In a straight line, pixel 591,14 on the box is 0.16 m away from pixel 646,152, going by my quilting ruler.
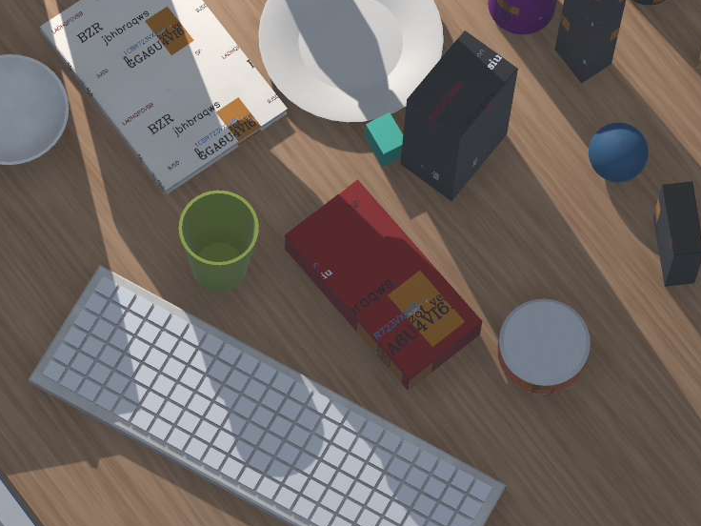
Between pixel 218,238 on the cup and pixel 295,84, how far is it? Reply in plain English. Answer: The direct distance between pixel 218,238 on the cup and pixel 295,84 works out to 0.17 m.
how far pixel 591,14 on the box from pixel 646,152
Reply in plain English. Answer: The segment joining pixel 591,14 on the box and pixel 646,152 has a length of 0.16 m.
